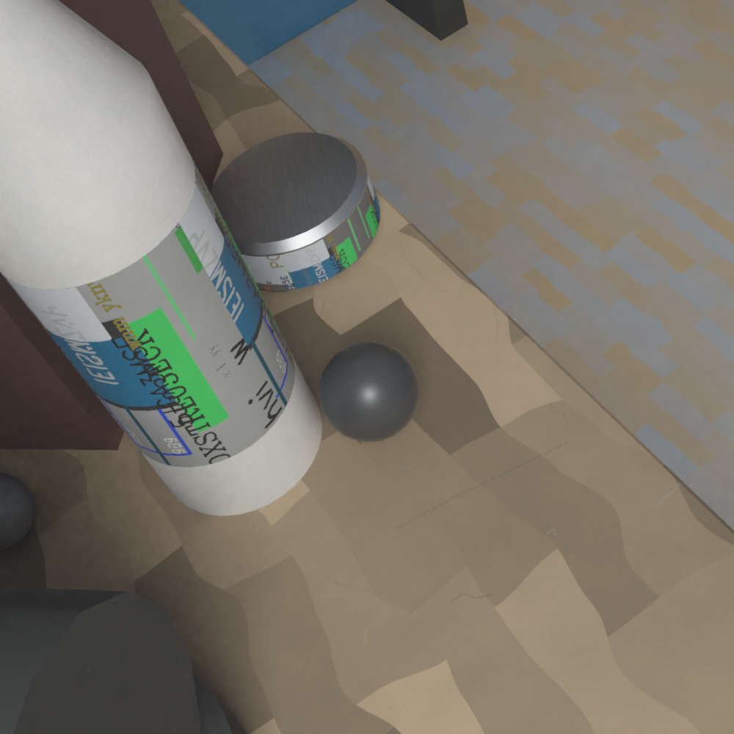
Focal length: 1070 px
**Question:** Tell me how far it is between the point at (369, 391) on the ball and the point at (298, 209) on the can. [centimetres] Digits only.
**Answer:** 12.3

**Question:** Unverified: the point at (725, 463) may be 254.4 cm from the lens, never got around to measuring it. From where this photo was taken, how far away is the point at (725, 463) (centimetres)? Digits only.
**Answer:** 143.3

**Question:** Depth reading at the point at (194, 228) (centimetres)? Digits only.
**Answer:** 35.8

